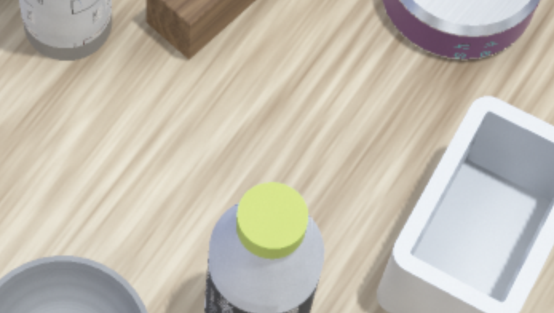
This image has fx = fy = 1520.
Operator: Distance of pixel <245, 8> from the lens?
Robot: 0.837 m.
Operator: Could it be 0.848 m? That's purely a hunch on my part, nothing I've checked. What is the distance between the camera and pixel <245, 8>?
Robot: 0.837 m.
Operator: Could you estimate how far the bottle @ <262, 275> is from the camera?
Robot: 0.658 m.
